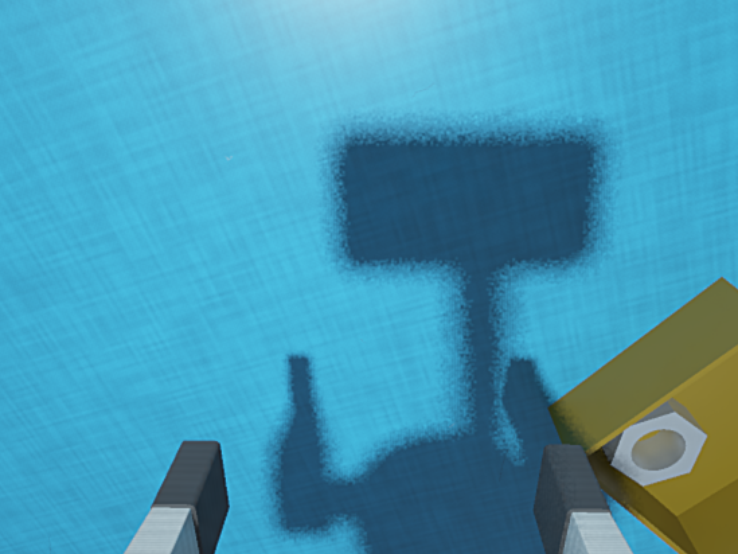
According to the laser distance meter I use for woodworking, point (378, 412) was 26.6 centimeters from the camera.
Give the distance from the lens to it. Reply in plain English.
The distance between the lens and point (378, 412) is 26.6 centimeters.
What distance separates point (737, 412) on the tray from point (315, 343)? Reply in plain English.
The 3D distance between point (737, 412) on the tray and point (315, 343) comes to 19.9 centimeters.
